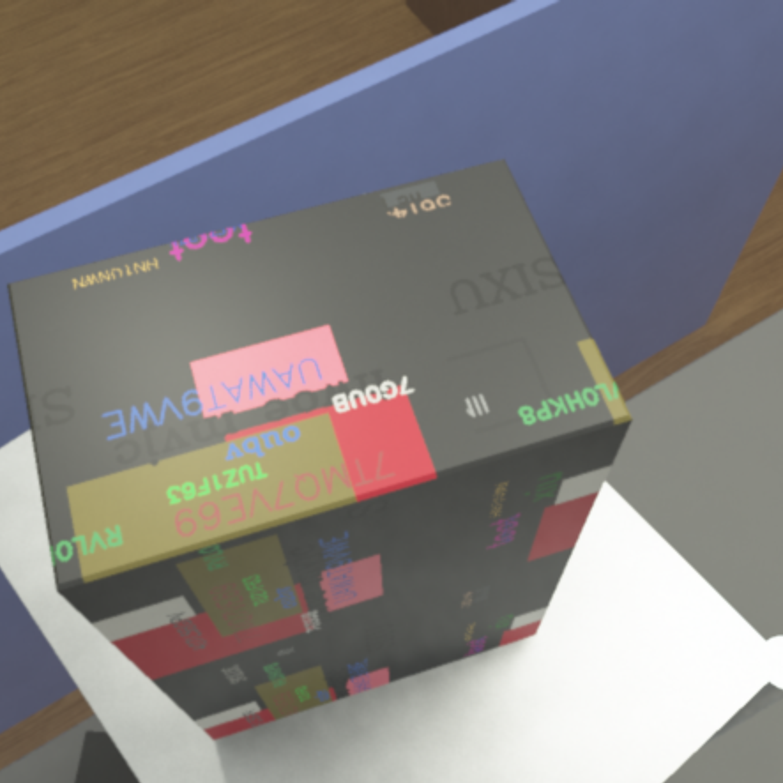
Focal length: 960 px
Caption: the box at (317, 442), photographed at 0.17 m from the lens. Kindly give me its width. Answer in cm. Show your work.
Depth = 17.0 cm, as given
Opposite edges: (46, 528), (613, 384)
Apparent span = sqrt((613 - 46)**2 + (528 - 384)**2) = 585 px
Actual span = depth * apparent span / focal length = 17.0 * 585 / 960 = 10.4 cm
